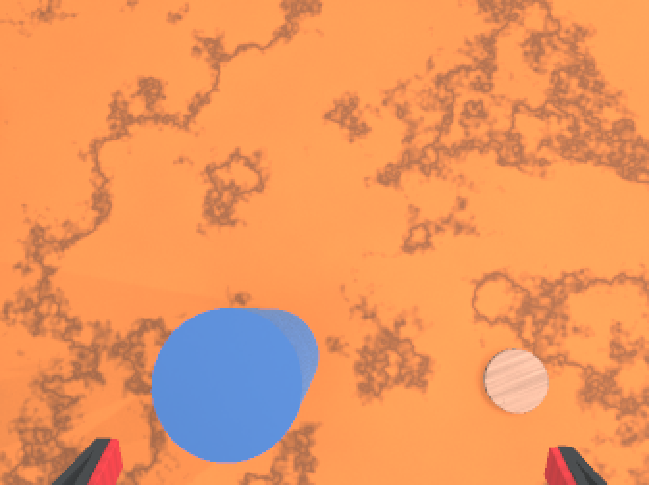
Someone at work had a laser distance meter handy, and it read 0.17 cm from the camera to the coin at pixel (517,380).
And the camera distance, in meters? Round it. About 0.17 m, going by the photo. Is 0.17 cm a typo?
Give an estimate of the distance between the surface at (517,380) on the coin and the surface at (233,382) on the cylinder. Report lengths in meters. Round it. 0.1 m
